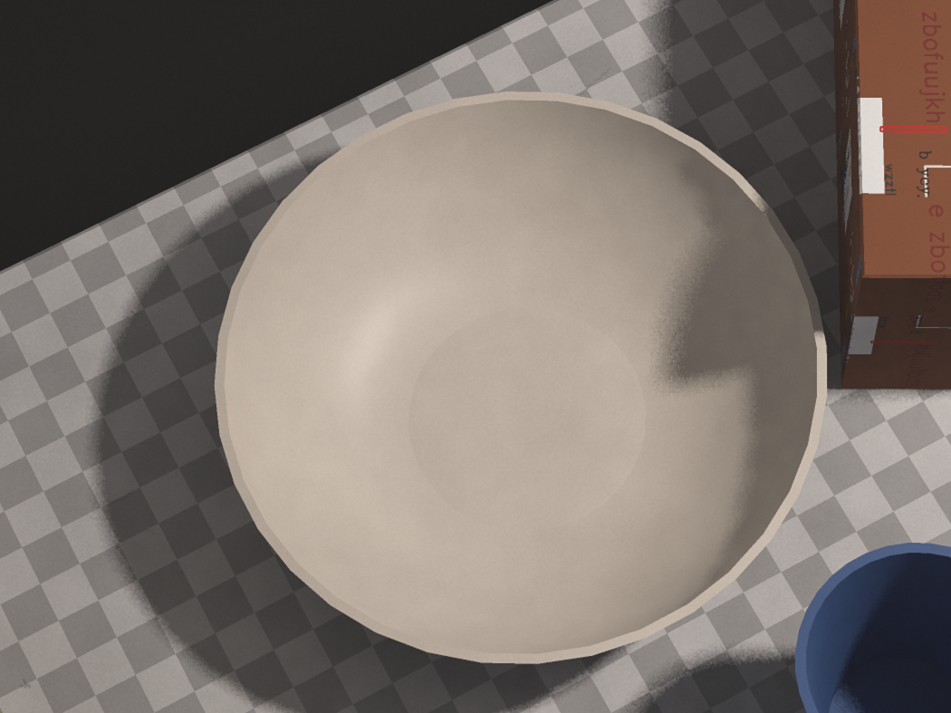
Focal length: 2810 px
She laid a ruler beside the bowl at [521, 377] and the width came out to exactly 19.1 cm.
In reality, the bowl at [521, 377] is 19.1 cm wide.
